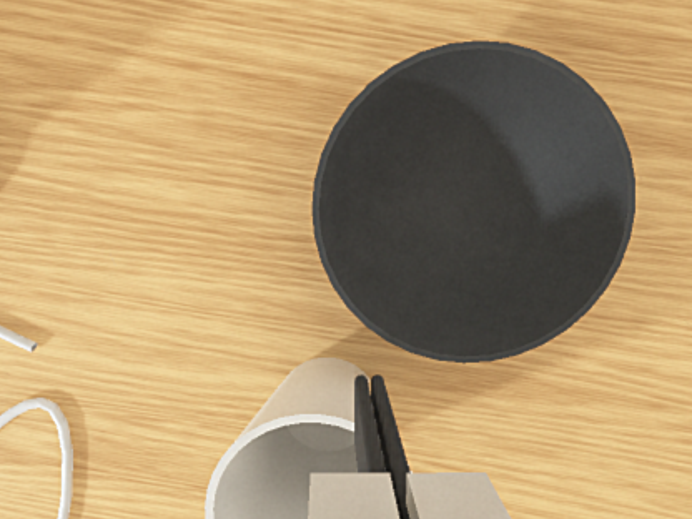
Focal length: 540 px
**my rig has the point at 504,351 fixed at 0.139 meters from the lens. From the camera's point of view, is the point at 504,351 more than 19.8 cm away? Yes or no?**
No.

